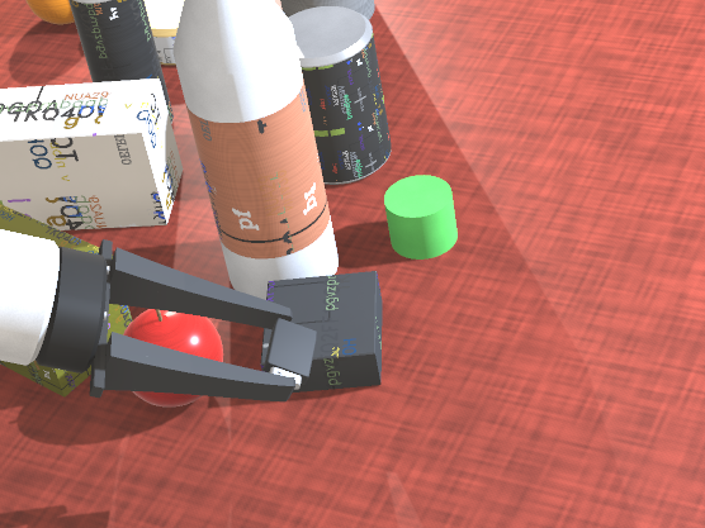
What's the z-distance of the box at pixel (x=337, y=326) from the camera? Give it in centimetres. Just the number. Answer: 108.8
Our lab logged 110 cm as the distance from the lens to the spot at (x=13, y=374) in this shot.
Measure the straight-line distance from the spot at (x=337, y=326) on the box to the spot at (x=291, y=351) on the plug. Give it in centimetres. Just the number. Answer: 12.6
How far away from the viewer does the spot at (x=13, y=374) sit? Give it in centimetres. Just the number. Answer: 110
